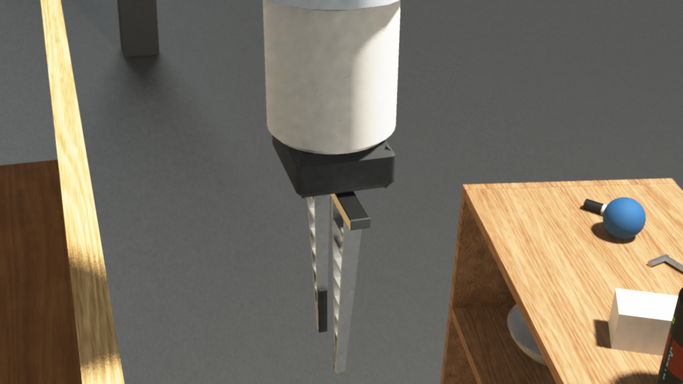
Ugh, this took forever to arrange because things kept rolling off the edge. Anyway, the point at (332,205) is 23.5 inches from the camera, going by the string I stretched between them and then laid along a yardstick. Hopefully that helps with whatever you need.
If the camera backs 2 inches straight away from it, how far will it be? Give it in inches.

25.5 inches

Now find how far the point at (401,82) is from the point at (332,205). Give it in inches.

Roughly 160.2 inches

